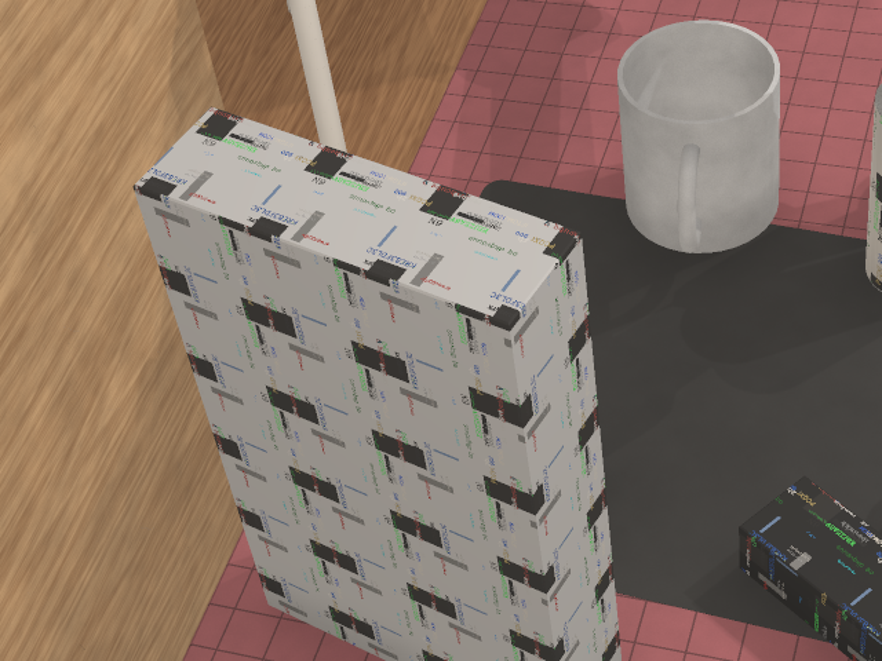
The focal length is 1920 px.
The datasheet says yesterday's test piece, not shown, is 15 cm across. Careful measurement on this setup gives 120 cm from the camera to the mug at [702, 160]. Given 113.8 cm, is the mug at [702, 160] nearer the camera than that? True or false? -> False.
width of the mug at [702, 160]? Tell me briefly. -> 10 cm wide.
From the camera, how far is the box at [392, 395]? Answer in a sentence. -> It's 87.1 cm away.
